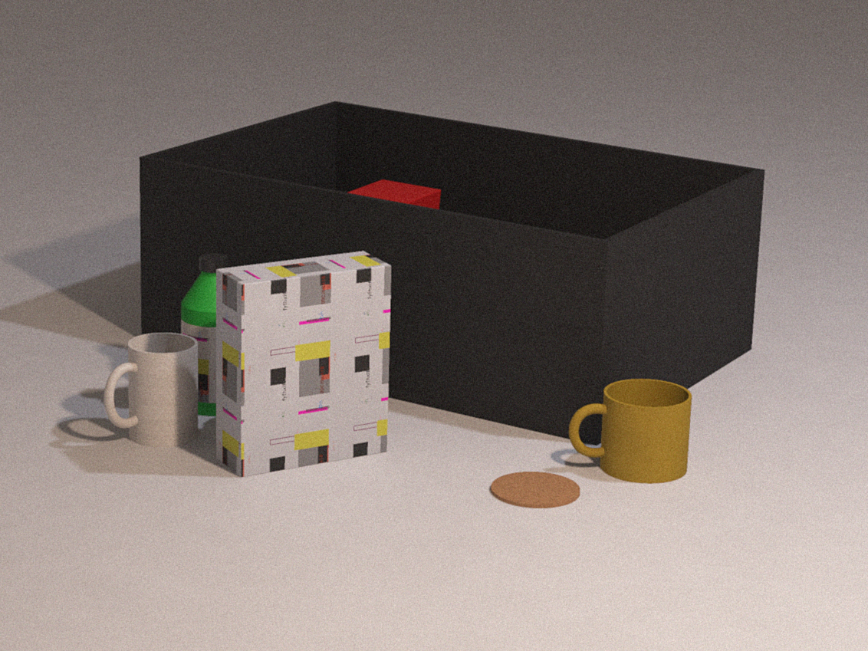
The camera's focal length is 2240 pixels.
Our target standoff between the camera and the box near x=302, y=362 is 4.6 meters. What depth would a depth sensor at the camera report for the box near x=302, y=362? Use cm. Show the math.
Physical size: about 17.4 cm
Edge pixels: (216, 364), (388, 364)
Size in the image = 388 - 216 = 172 px
Distance = focal length * physical size / size in the image = 2240 * 17.4 / 172 = 226.6 cm
